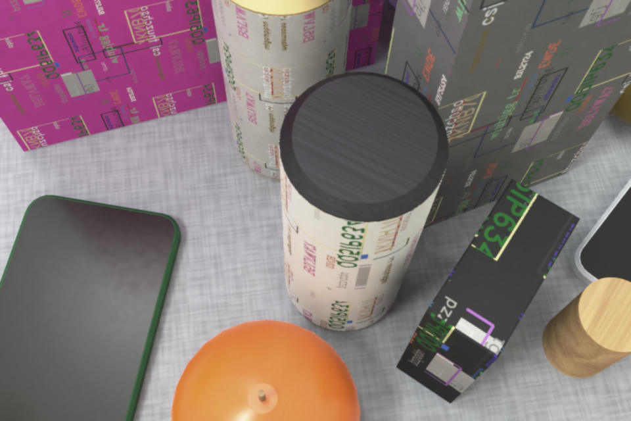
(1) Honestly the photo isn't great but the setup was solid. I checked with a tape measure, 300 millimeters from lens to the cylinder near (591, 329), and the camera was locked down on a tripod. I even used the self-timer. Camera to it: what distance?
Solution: 300 millimeters.
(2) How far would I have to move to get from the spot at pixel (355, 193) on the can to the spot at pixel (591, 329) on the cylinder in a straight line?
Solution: 132 millimeters.
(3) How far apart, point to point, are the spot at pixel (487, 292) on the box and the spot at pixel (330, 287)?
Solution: 60 millimeters.
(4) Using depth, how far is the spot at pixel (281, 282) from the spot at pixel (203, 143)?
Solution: 85 millimeters.
